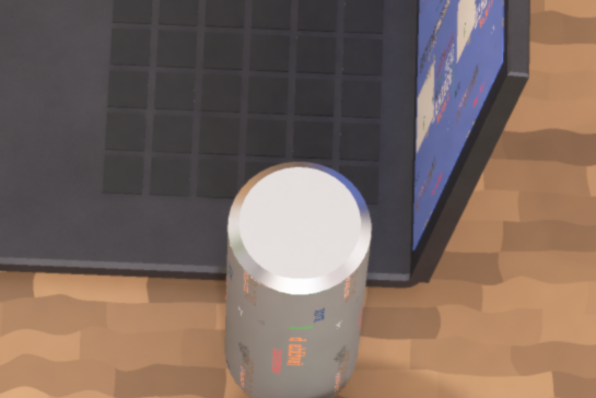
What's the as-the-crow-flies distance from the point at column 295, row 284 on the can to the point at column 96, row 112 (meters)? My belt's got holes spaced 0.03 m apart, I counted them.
In the real scene, the point at column 295, row 284 on the can and the point at column 96, row 112 are separated by 0.19 m, point to point.
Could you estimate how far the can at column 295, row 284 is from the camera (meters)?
Along the camera's viewing axis, the can at column 295, row 284 is 1.47 m out.
